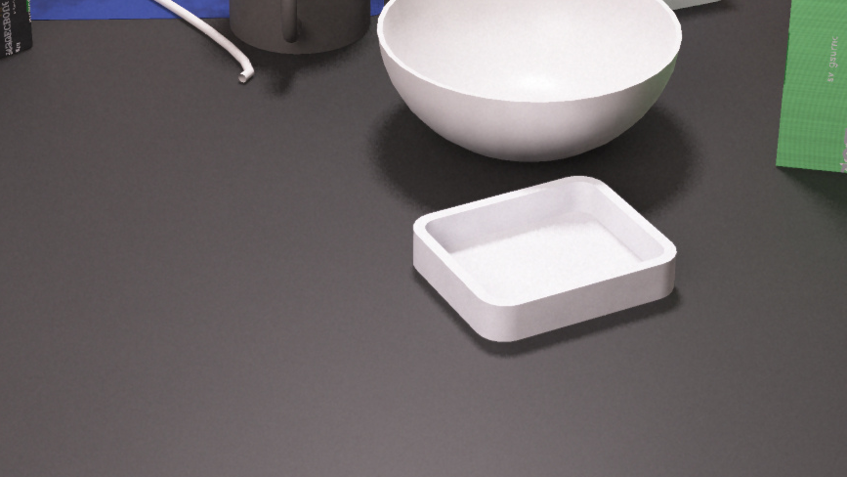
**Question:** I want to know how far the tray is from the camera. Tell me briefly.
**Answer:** Relative to the camera, the tray sits at a depth of 1.37 m.

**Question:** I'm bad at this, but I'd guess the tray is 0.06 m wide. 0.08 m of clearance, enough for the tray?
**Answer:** nope

